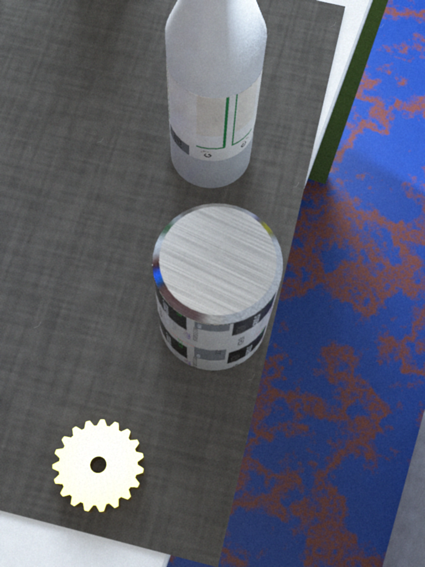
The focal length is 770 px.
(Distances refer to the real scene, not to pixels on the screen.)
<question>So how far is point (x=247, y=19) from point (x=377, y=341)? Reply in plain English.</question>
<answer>Around 40.7 in.</answer>
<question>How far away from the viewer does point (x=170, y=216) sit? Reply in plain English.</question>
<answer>Somewhere near 22.2 in.</answer>
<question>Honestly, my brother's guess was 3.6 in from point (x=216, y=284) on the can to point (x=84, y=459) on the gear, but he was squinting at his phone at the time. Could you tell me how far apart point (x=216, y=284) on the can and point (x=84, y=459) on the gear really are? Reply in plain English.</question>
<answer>About 5.9 in.</answer>
